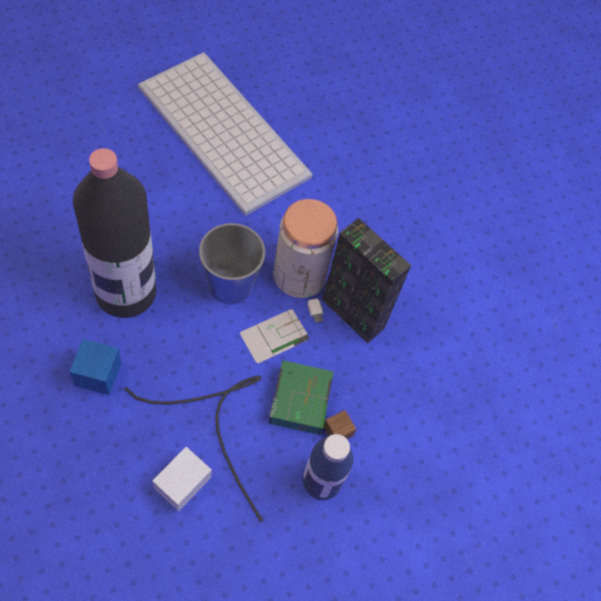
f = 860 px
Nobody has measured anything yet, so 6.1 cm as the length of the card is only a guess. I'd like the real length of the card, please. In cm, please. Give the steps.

Distance from the camera ~ 122.2 cm
Endpoints: (247, 348), (300, 323)
Size in pixels = sqrt((300 - 247)**2 + (348 - 323)**2) = 59 px
Physical size = distance from the camera * size in pixels / focal length = 122.2 * 59 / 860 = 8.4 cm
